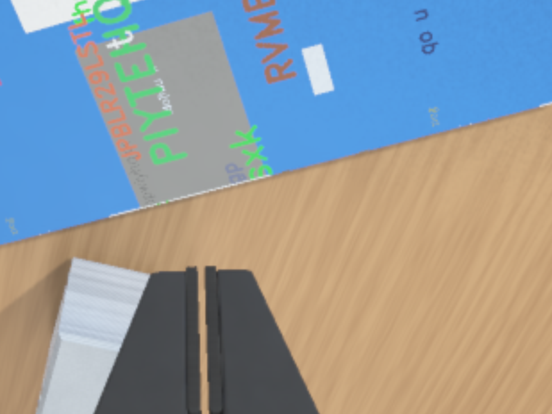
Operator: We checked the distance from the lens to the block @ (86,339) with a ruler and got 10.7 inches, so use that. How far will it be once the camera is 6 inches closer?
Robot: That would be 4.7 inches.
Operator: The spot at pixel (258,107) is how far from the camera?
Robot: It's 9.9 inches away.
